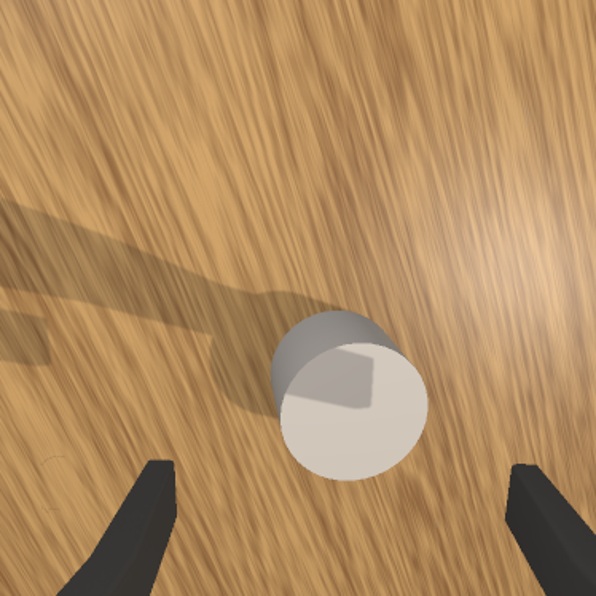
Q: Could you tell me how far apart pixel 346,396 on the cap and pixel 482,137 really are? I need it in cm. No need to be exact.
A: Approximately 9 cm.
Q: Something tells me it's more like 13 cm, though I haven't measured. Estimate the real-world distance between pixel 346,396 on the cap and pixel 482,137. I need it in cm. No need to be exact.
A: Approximately 9 cm.
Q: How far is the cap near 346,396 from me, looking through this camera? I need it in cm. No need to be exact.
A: Approximately 16 cm.
